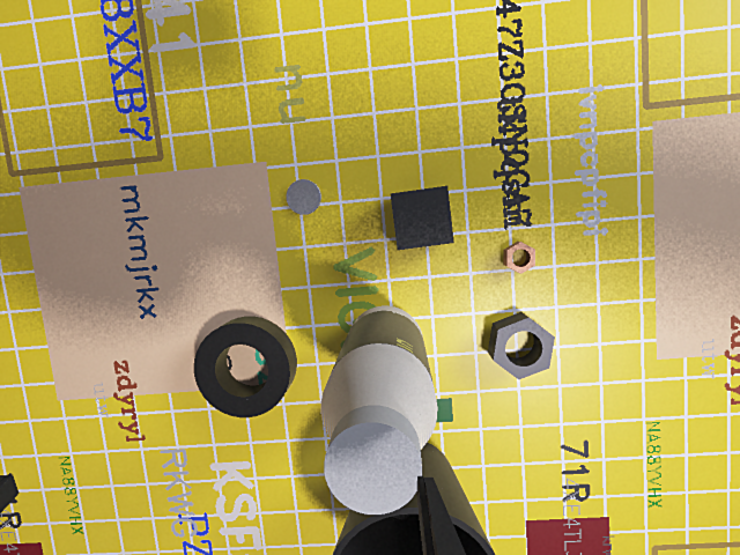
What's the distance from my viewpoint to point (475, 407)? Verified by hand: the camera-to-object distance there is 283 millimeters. 283 millimeters
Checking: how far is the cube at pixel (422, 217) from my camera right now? ~241 millimeters
